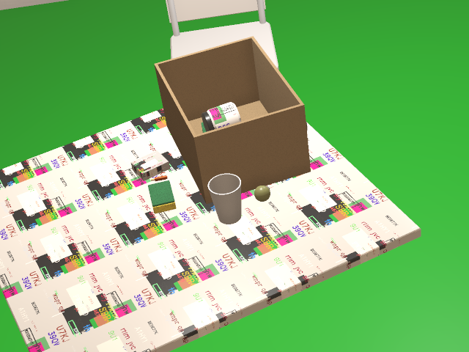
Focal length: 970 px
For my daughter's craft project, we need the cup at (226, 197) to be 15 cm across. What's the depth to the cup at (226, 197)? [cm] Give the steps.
True size ≈ 7.3 cm
Endpoints: (212, 199), (240, 199)
Size in pixels = 240 - 212 = 28 px
Distance = focal length × true size / size in pixels = 970 × 7.3 / 28 = 252.9 cm
